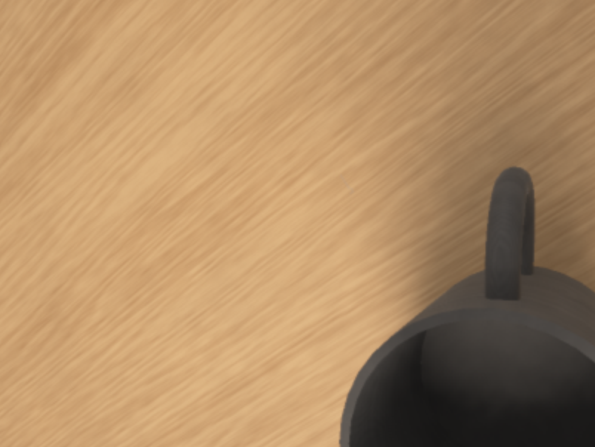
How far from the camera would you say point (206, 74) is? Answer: Its depth is about 27.9 cm.
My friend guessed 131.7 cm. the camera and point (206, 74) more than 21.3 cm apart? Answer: yes
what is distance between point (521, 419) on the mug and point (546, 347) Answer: Approximately 3.1 cm.
